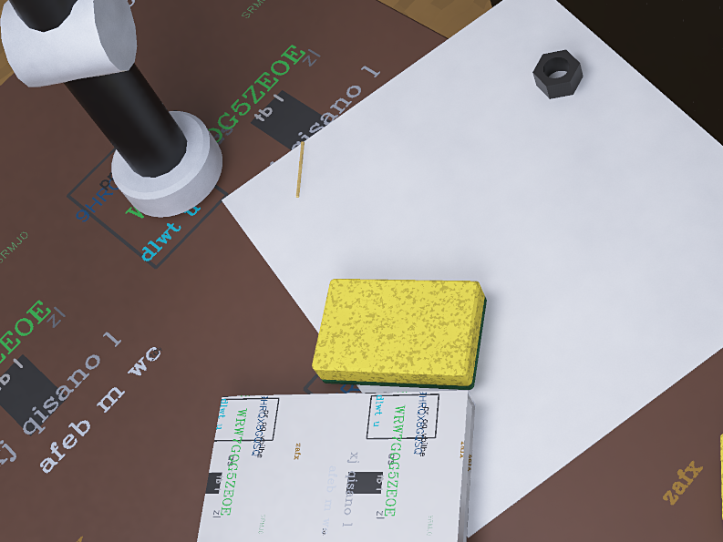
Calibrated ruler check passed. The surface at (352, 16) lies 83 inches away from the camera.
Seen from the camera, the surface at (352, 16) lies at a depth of 83 inches.
